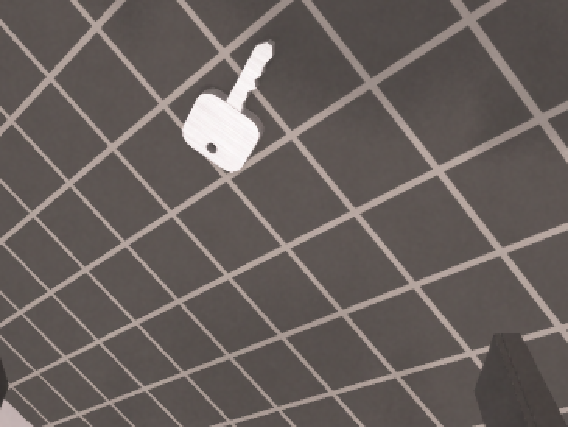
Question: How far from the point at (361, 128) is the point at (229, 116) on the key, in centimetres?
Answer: It comes to 4.2 cm.

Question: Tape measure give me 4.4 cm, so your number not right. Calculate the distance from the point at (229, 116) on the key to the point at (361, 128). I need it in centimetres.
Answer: 4.4 cm, going by the figure you gave.

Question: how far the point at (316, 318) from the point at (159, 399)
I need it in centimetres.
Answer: 12.2 cm

